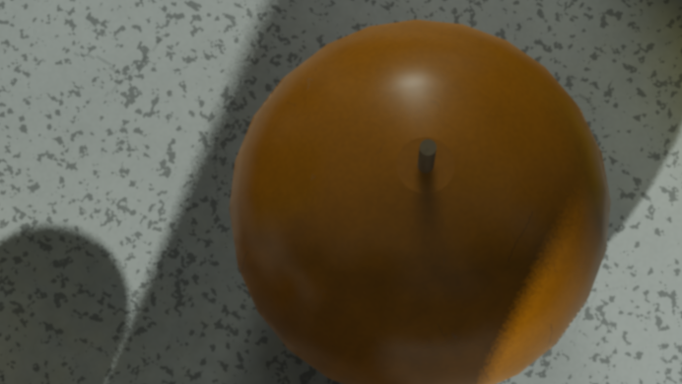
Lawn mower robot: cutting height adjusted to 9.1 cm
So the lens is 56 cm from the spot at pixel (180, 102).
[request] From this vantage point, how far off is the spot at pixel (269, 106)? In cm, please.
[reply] 50.4
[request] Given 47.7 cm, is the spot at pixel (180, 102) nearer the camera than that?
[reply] no
